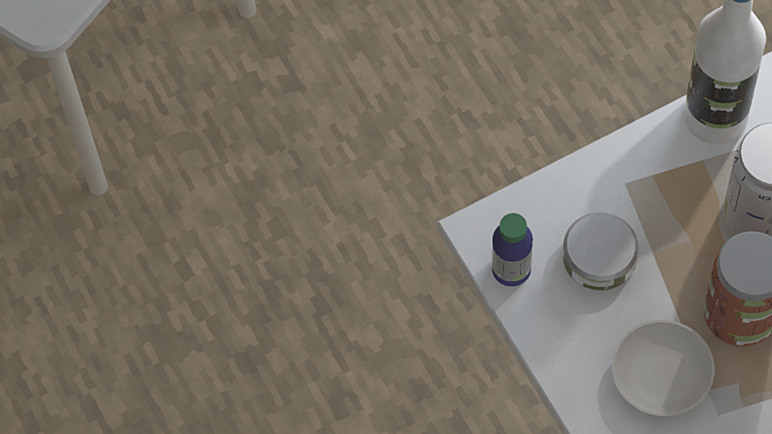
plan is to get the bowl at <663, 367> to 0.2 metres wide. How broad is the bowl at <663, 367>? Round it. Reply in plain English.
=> The bowl at <663, 367> has a width of 0.1 metres.
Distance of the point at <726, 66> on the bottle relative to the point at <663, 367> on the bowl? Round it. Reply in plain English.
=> Straight-line distance, the point at <663, 367> on the bowl to the point at <726, 66> on the bottle: 0.3 metres.
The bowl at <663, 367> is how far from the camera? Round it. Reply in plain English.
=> The bowl at <663, 367> is at a depth of 2.5 metres.
